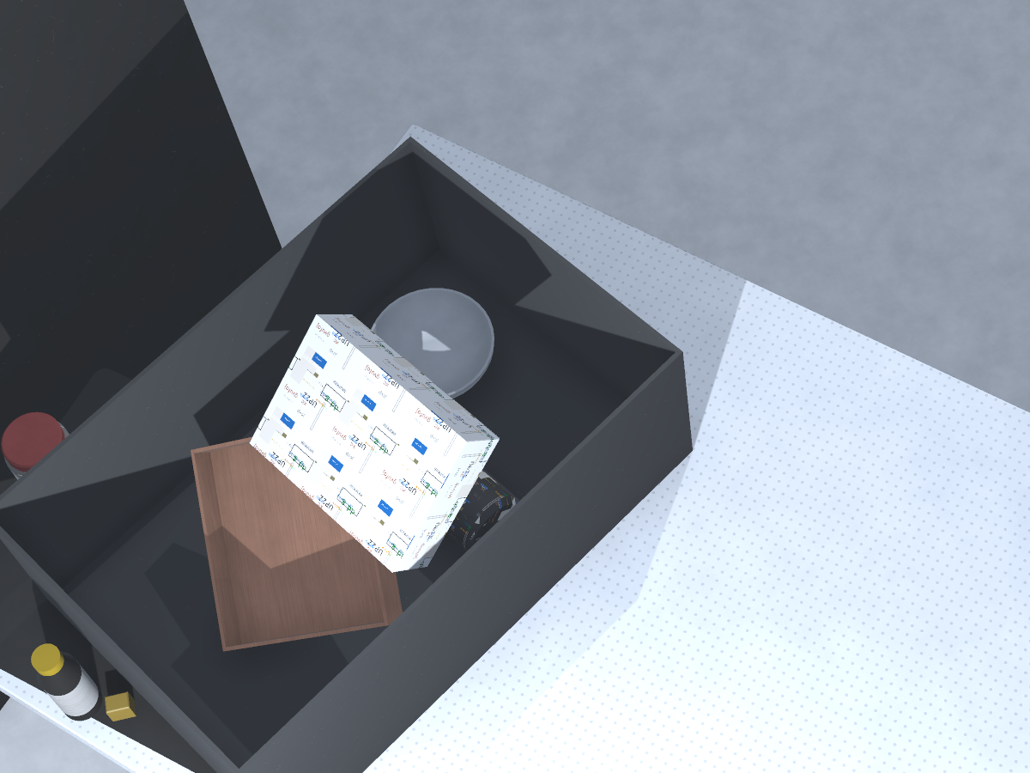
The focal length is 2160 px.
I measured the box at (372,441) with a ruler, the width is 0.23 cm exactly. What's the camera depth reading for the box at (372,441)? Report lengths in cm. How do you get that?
0.23 cm can't be right, so I'll go by the picture.
Physical span: about 22.6 cm
Opposite edges: (287, 372), (457, 514)
Span in the image = sqrt((457 - 287)^2 + (514 - 372)^2) = 222 px
Depth = focal length * physical span / span in the image = 2160 * 22.6 / 222 = 219.9 cm
